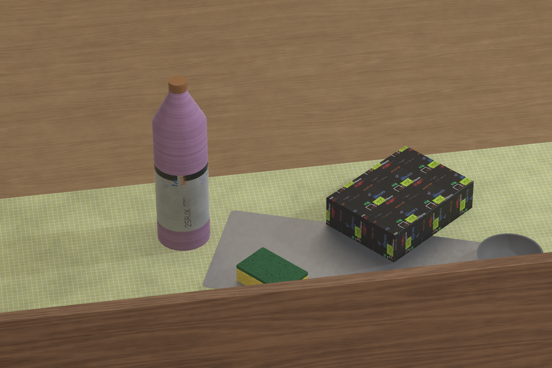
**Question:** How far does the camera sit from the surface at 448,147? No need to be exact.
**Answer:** About 5.2 m.

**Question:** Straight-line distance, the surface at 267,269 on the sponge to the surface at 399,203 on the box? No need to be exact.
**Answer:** About 0.3 m.

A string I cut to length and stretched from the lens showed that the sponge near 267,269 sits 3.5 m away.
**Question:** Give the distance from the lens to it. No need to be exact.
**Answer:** 3.5 m.

